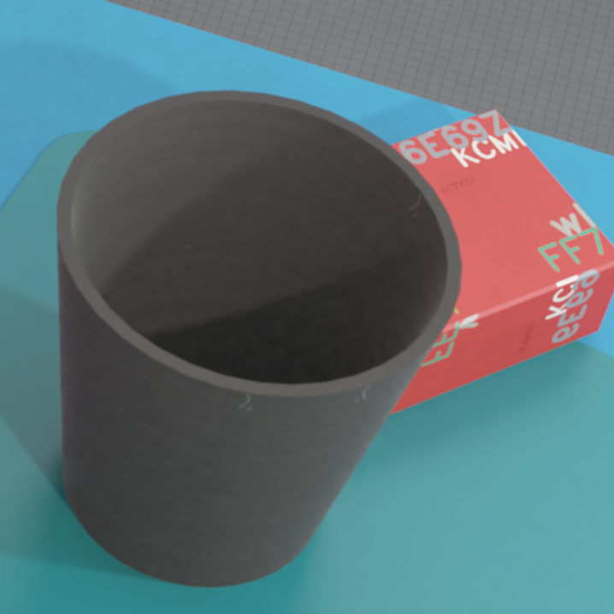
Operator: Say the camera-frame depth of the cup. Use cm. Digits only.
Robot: 67.6
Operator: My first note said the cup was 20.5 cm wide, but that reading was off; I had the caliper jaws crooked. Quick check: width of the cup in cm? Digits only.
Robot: 7.7
